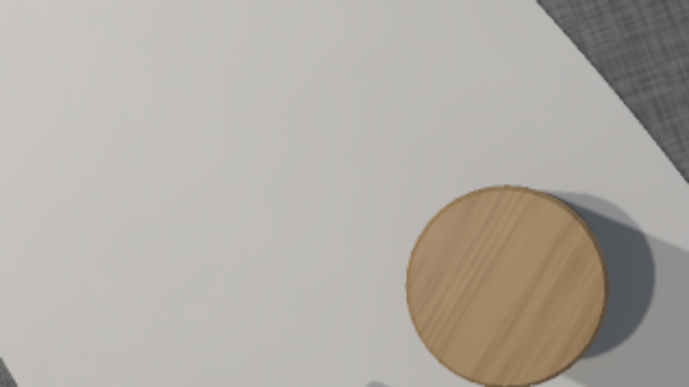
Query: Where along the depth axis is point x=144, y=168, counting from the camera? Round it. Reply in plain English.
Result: The camera is separated from point x=144, y=168 by 24cm.
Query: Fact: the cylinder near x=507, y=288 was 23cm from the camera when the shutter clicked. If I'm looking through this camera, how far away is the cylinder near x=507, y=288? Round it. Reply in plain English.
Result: The camera is separated from the cylinder near x=507, y=288 by 23cm.
